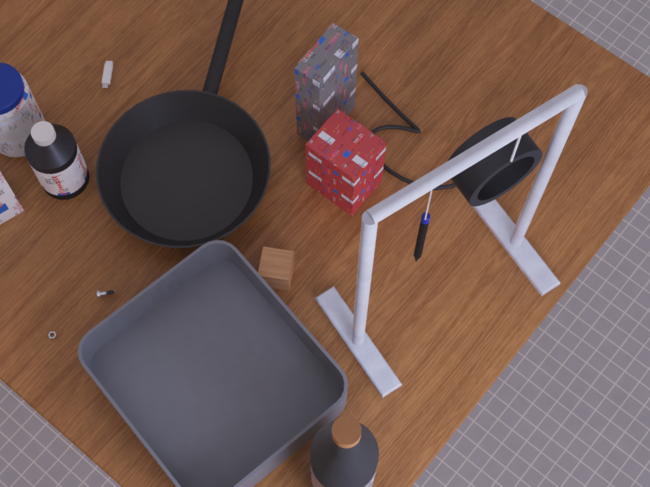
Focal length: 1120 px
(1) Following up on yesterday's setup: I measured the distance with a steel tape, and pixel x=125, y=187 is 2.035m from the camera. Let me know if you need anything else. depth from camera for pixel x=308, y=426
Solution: 1.79m
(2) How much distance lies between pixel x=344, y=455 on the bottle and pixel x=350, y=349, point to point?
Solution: 0.398m
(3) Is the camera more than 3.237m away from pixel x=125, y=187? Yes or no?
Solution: no
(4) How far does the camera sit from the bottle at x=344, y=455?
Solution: 1.53m
